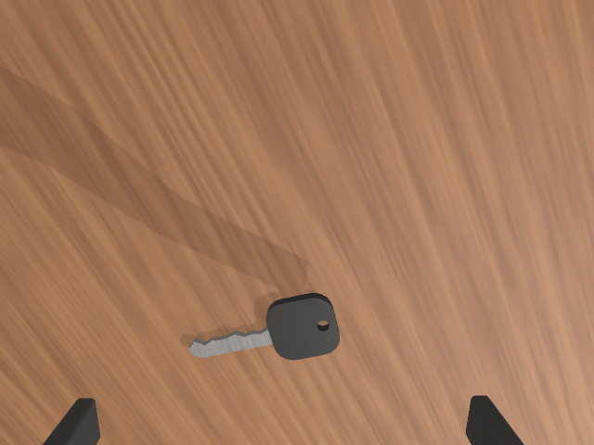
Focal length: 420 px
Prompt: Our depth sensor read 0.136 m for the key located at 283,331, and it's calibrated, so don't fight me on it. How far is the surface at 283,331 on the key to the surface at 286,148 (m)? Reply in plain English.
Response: Straight line: 0.058 m.

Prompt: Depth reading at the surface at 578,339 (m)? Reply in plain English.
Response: 0.137 m.

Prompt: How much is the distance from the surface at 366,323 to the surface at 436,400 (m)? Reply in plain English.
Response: Straight line: 0.041 m.

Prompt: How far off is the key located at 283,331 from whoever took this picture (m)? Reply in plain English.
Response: Depth: 0.136 m.

